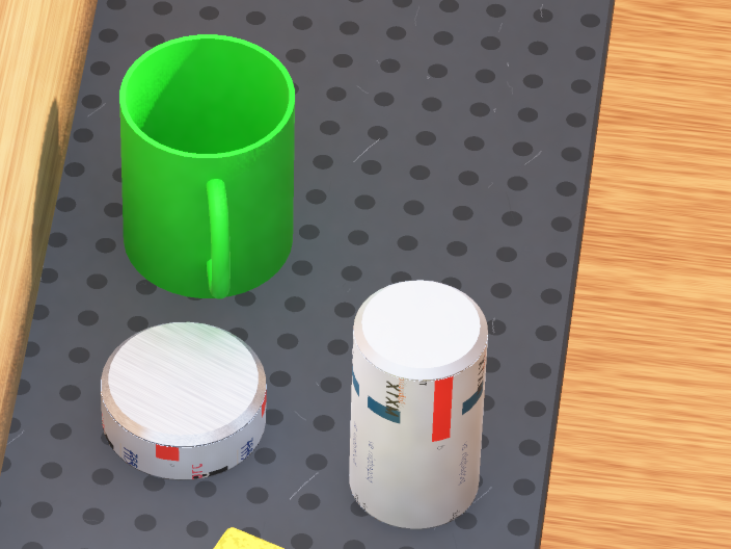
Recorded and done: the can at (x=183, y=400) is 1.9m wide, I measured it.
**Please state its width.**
It looks closer to 0.08m, so I'd double-check that 1.9m.

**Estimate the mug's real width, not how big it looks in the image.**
0.09m.

